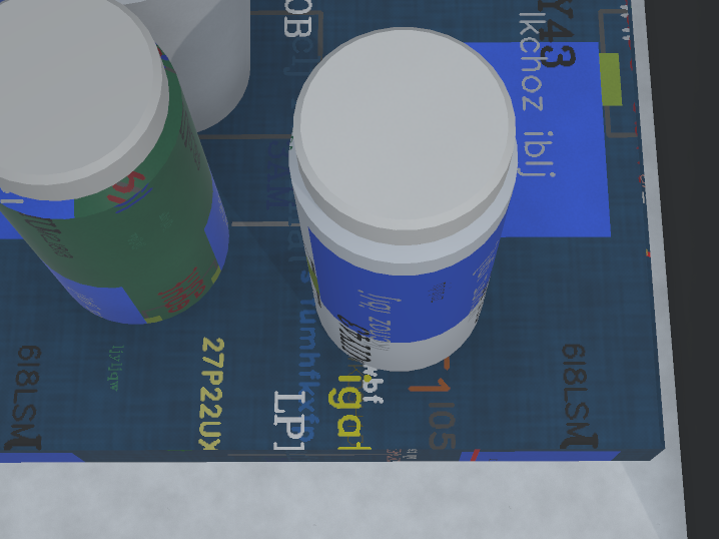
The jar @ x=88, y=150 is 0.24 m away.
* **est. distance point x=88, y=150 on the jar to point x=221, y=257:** 0.092 m
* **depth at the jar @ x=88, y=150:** 0.24 m
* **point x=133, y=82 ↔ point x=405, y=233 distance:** 0.065 m
